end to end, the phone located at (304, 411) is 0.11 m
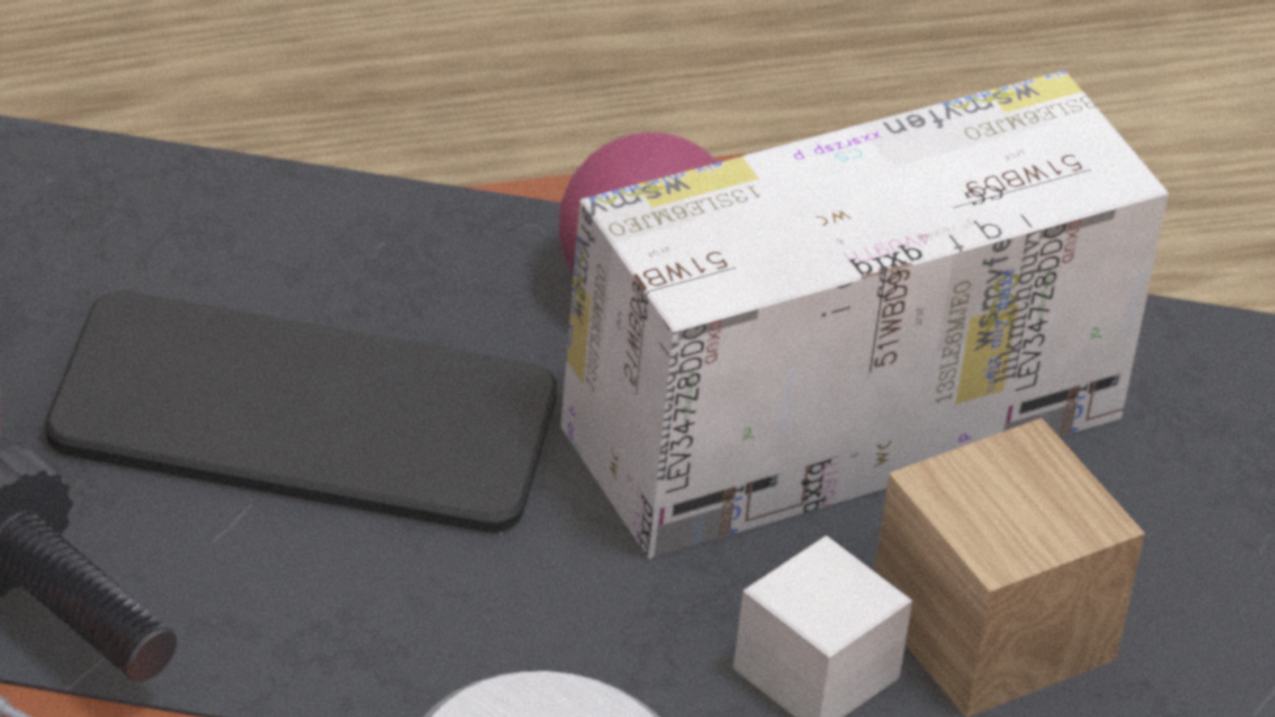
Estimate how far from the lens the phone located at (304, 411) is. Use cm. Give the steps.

True size ≈ 11.0 cm, as given
Endpoints: (67, 367), (540, 453)
Size in pixels = √((540 − 67)² + (453 − 367)²) = 481 px
Focal length ≈ 4400 px
Depth = focal length × true size / size in pixels = 4400 × 11.0 / 481 = 100.6 cm
